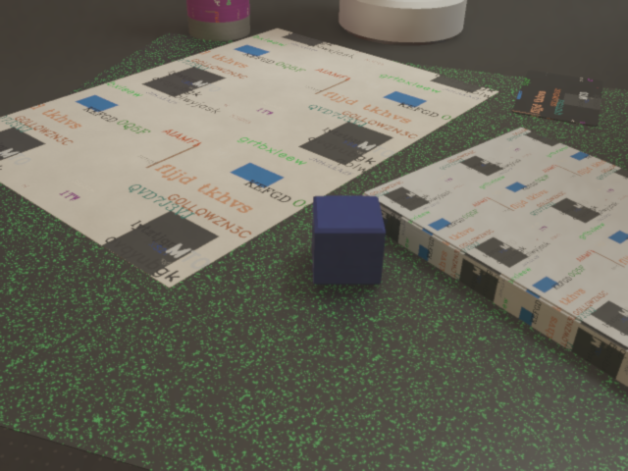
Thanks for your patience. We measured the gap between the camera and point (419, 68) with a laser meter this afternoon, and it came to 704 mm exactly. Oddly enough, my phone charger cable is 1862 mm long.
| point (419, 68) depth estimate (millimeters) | 704 |
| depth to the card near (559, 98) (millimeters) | 641 |
